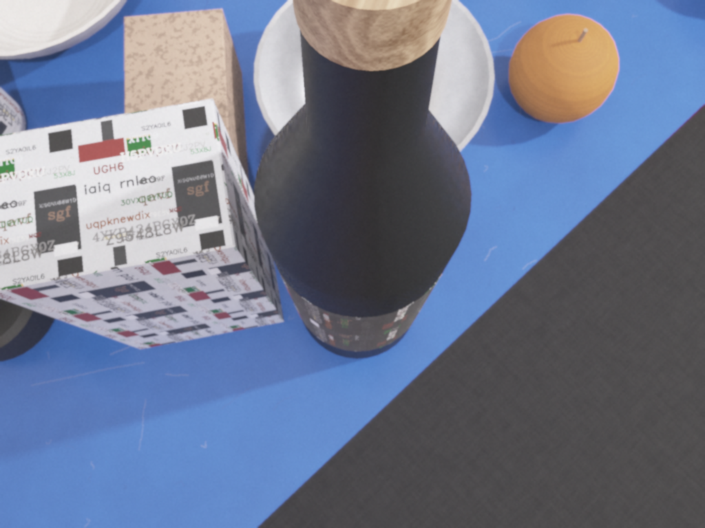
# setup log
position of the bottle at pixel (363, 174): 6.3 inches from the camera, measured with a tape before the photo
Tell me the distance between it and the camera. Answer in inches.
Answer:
6.3
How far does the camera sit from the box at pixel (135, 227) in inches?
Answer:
9.1
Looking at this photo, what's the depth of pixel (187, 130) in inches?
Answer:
9.5
